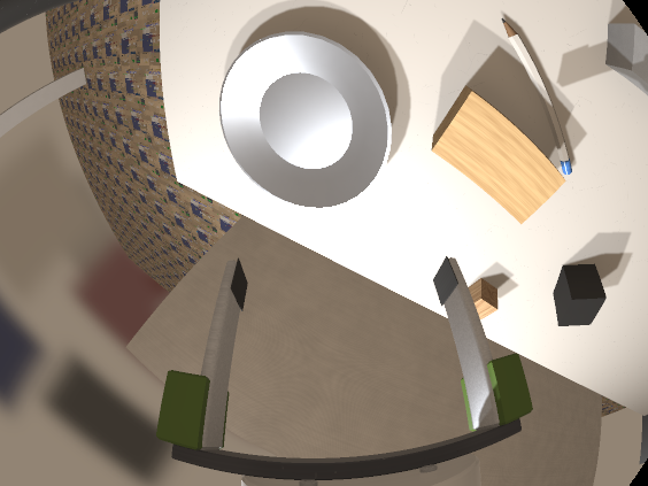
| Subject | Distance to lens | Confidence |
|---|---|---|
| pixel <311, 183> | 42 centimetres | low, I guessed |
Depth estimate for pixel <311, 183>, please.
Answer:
It's roughly 26.2 centimetres from the lens.
